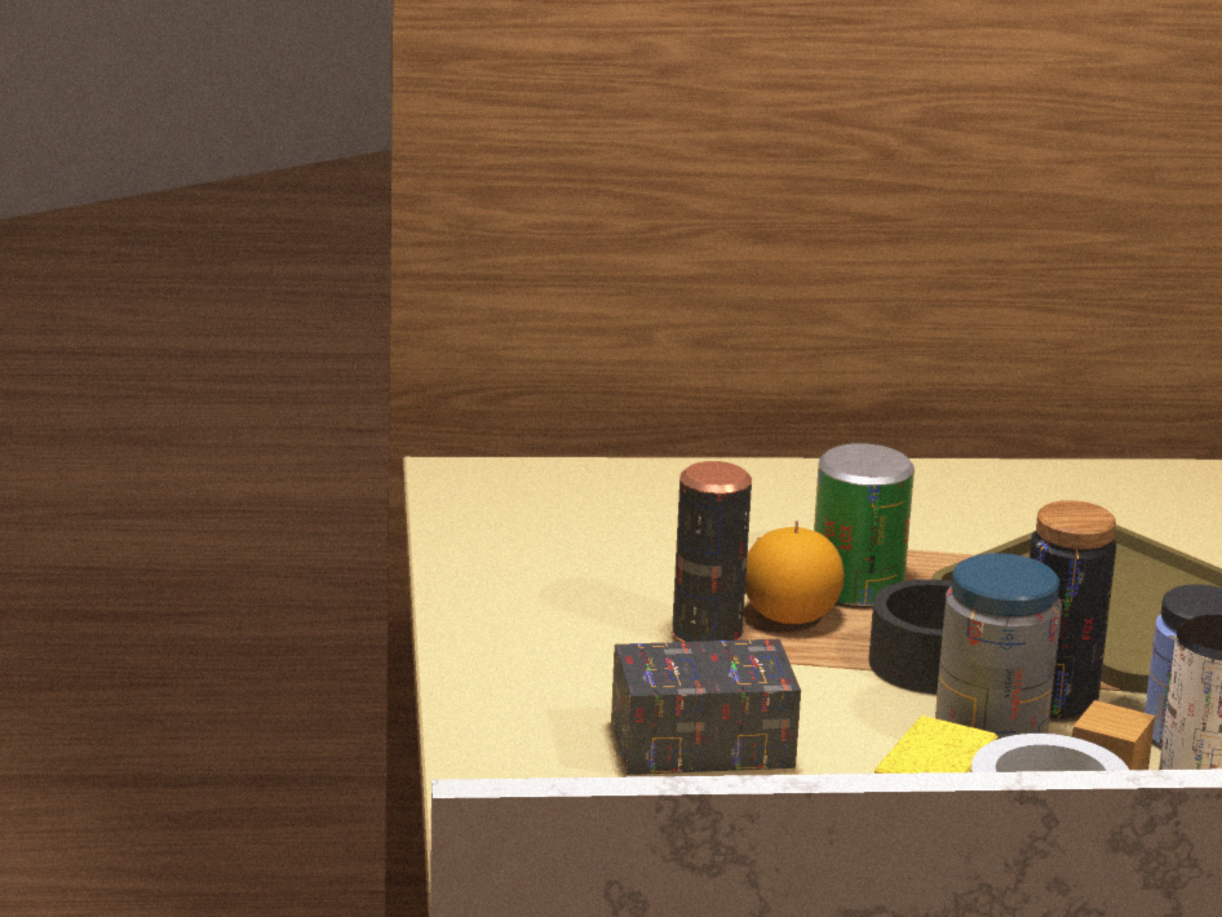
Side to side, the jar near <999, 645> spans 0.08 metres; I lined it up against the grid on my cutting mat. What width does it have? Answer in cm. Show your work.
True size = 8.0 cm, as given
So the width is 8.0 cm.
